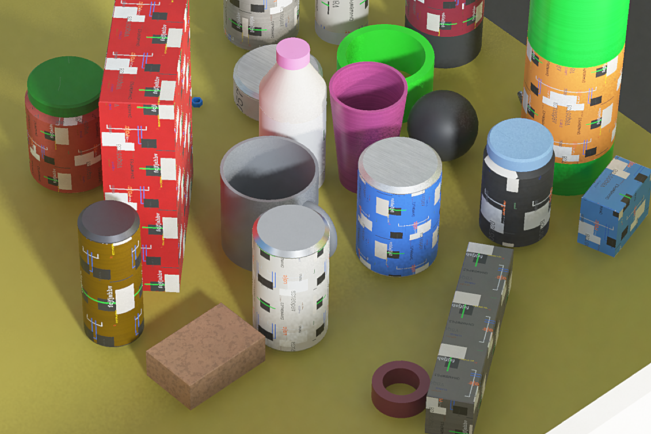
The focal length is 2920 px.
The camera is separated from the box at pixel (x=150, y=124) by 2.46 metres.
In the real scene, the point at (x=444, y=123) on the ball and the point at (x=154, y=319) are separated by 0.33 metres, point to point.
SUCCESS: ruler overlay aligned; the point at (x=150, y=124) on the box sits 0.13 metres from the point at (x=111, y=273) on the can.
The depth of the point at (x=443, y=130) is 2.64 metres.
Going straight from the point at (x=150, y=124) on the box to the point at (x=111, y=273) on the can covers 0.13 metres.
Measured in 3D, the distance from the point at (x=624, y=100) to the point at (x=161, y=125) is 1.34 metres.
